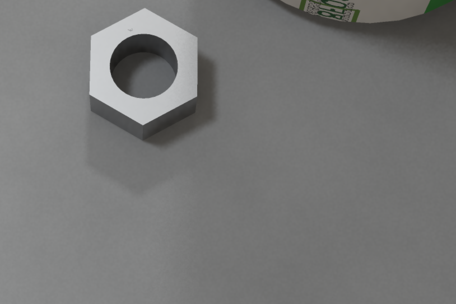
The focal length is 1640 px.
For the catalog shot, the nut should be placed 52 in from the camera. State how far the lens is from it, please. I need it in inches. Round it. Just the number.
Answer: 16
